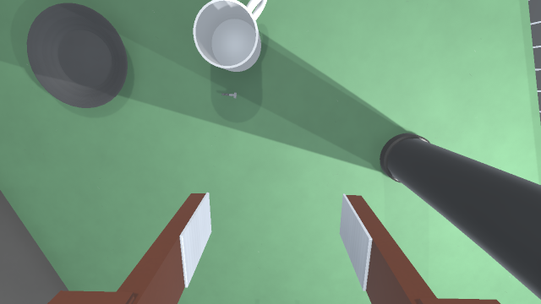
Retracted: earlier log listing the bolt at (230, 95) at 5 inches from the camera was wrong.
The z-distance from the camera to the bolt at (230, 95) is 17 inches.
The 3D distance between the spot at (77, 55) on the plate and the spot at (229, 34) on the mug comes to 10 inches.
